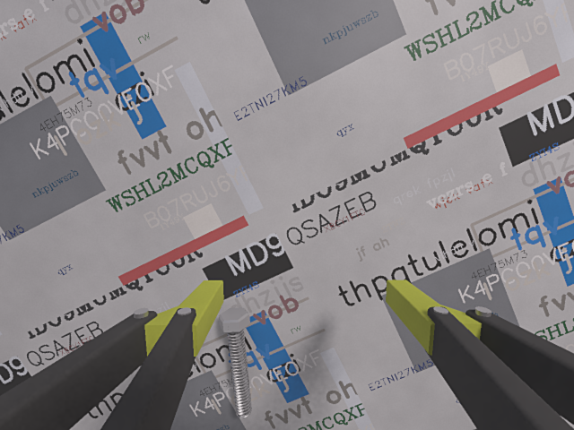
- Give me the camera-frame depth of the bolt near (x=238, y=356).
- 180mm
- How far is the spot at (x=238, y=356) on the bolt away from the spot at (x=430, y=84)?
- 220mm
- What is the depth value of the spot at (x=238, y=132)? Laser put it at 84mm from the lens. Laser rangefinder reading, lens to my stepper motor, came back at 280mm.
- 84mm
